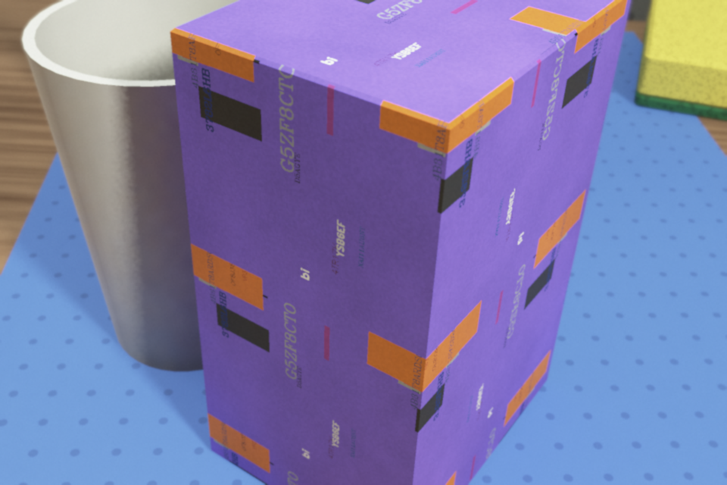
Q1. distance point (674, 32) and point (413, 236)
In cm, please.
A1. around 34.2 centimeters

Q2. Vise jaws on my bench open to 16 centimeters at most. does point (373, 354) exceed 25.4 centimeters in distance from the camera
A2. no

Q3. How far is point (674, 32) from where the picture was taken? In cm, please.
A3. around 45.6 centimeters

